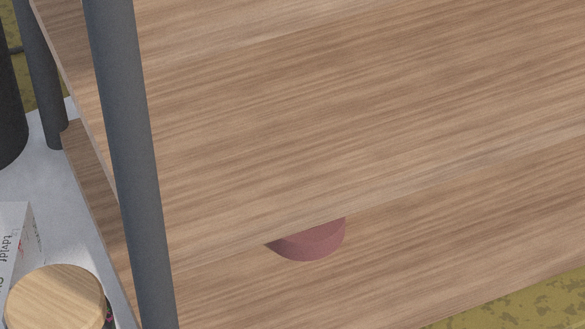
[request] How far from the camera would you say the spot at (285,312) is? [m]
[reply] 0.7 metres
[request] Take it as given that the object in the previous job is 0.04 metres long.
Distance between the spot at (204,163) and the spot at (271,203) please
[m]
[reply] 0.05 metres
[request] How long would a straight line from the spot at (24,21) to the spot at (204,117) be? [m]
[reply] 0.19 metres
